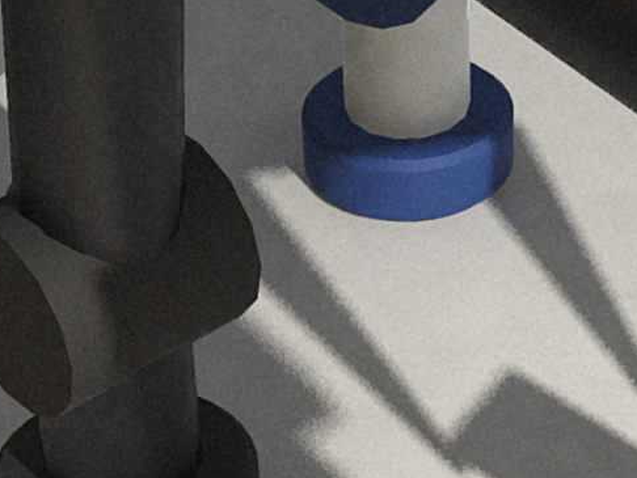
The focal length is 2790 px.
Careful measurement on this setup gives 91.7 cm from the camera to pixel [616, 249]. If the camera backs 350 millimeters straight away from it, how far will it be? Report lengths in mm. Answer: 1267
